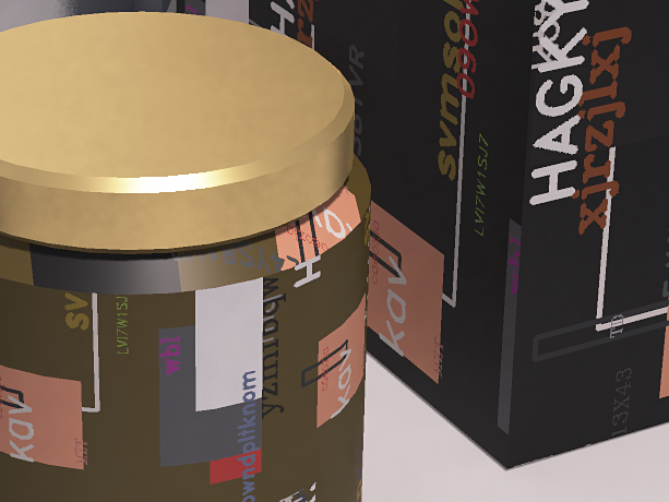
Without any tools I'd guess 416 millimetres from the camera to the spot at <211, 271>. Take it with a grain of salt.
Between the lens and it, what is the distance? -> 457 millimetres
